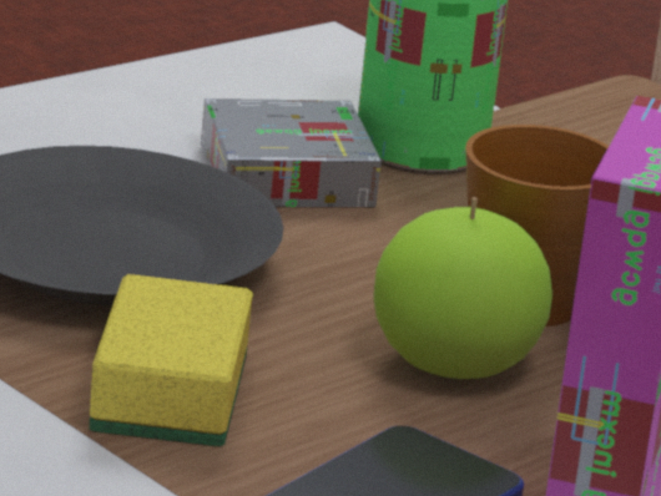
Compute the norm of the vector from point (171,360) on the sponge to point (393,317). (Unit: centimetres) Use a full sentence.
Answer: Between point (171,360) on the sponge and point (393,317), the distance is 11.6 cm.
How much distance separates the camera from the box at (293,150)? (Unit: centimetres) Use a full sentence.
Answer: The camera sees the box at (293,150) at a depth of 151.1 cm.
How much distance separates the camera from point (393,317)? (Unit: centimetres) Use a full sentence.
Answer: Seen from the camera, point (393,317) lies at a depth of 132.8 cm.
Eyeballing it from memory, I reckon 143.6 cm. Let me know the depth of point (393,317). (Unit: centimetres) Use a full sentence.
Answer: Along the camera's viewing axis, point (393,317) is 132.8 cm out.
